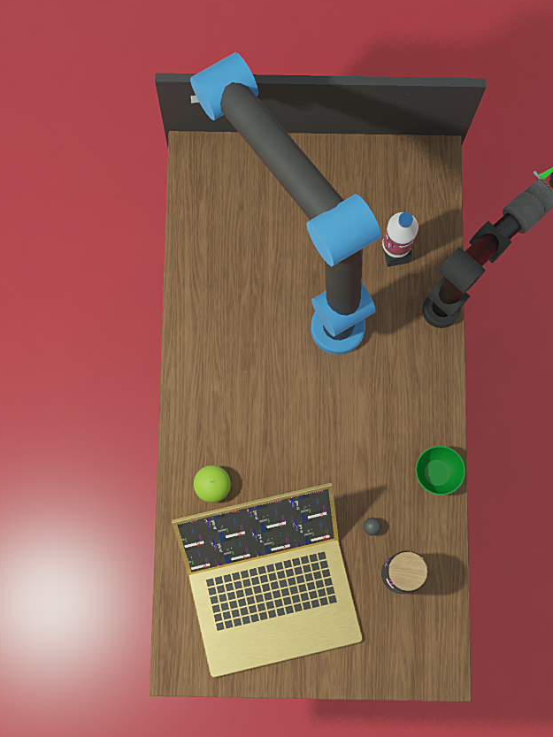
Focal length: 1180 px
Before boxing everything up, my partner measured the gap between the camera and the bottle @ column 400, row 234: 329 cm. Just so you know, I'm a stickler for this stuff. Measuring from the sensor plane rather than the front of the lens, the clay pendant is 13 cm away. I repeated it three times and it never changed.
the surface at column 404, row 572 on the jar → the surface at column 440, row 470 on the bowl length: 37 cm
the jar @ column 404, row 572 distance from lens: 317 cm
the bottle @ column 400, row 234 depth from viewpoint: 329 cm
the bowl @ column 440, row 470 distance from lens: 341 cm
